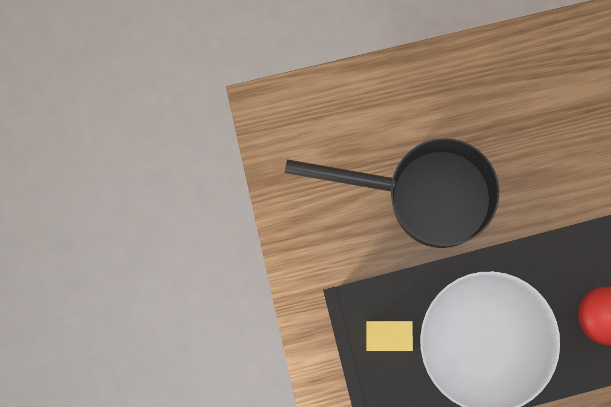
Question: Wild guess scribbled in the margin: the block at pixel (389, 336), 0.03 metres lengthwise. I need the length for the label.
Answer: ~0.06 metres

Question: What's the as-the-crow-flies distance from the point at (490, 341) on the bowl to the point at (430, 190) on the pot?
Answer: ~0.347 metres

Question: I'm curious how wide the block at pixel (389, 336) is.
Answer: ~0.039 metres

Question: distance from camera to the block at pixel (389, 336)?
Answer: ~1.071 metres

